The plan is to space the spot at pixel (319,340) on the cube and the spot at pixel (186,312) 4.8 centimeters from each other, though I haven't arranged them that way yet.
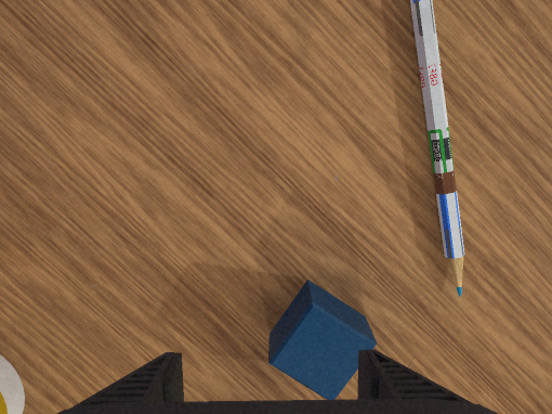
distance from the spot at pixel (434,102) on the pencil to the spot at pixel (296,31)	6 centimeters.
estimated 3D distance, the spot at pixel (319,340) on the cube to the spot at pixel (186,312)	6.3 centimeters.
